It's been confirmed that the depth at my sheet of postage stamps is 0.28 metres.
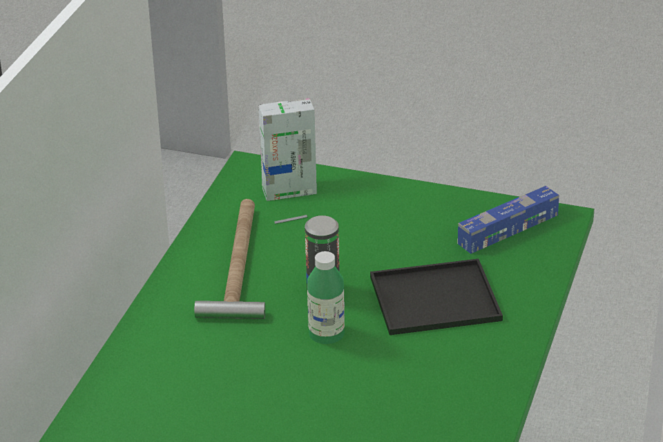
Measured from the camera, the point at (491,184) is 4.5 metres away.
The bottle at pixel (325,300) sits 2.64 metres from the camera.
